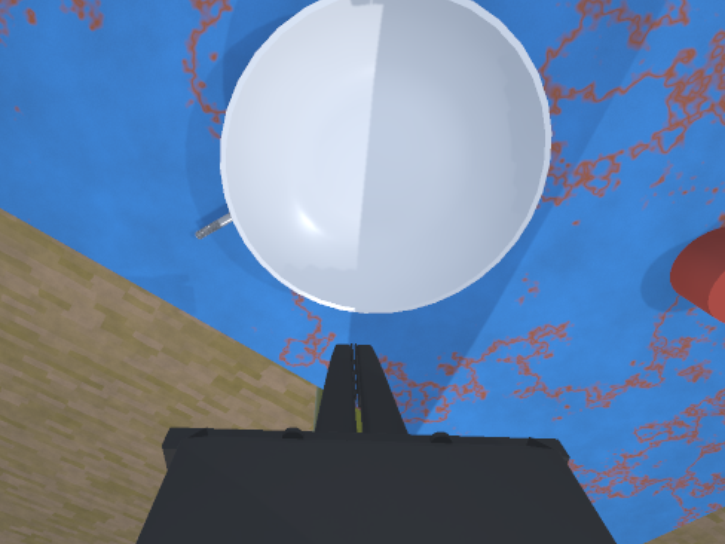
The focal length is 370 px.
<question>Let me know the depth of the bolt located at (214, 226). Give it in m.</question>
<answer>0.237</answer>
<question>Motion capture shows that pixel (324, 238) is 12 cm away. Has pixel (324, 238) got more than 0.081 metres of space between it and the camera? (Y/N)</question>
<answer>Y</answer>
